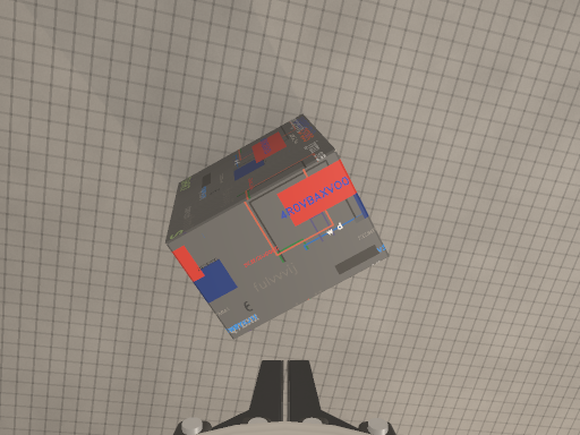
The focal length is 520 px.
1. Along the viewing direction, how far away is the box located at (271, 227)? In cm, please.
About 21 centimetres.
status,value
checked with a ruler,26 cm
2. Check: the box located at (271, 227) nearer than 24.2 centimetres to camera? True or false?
False.
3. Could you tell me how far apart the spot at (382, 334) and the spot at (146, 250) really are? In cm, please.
About 19.4 centimetres.
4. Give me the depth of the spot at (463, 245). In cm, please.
About 39.7 centimetres.
